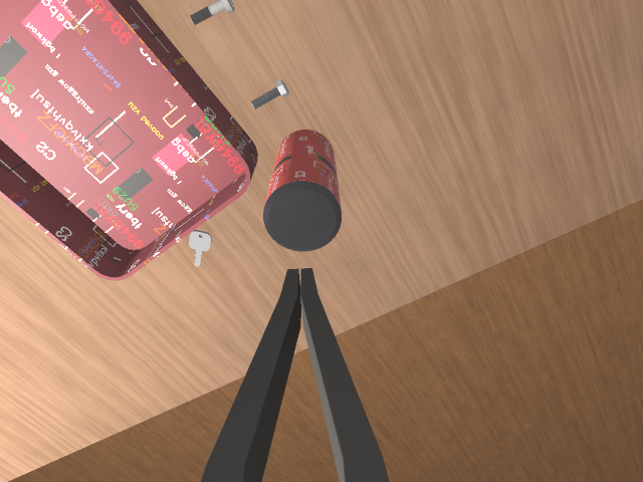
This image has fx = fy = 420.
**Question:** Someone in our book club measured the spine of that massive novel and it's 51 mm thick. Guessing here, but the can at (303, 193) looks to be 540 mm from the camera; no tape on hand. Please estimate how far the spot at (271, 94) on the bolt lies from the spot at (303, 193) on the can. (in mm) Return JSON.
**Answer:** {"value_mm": 134}

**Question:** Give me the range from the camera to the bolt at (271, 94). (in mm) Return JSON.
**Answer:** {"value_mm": 362}

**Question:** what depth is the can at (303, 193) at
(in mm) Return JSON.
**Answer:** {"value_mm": 272}

